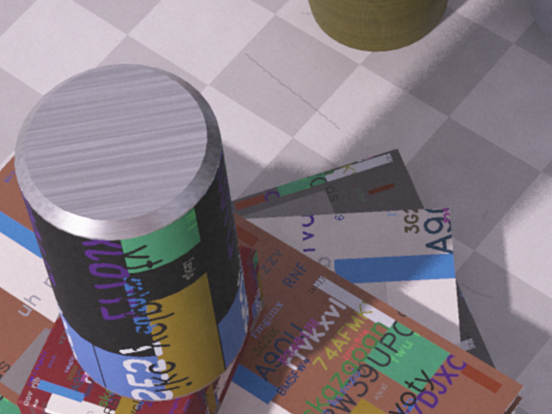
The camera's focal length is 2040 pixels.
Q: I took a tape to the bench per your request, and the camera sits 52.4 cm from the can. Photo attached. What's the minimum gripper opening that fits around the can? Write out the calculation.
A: Distance from the camera ≈ 52.4 cm (as stated)
Opposite edges: (42, 256), (232, 209)
Apparent size = √((232 − 42)² + (256 − 209)²) = 196 px
Actual size = distance from the camera × apparent size ÷ focal length = 52.4 × 196 ÷ 2040 = 5.0 cm
